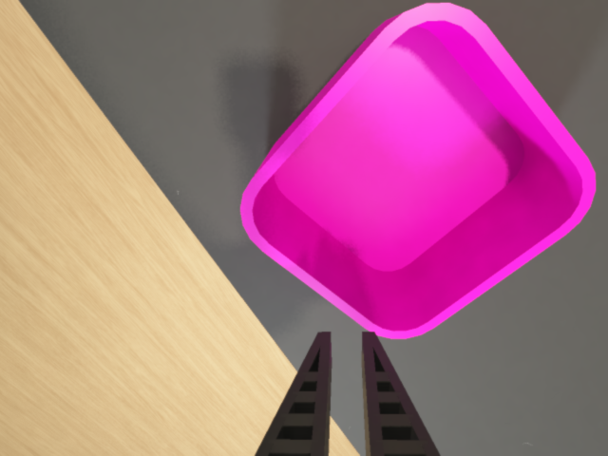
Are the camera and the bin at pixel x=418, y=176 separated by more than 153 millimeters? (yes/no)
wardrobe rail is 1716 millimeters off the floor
yes
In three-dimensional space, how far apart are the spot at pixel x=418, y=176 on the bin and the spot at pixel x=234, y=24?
139 millimeters
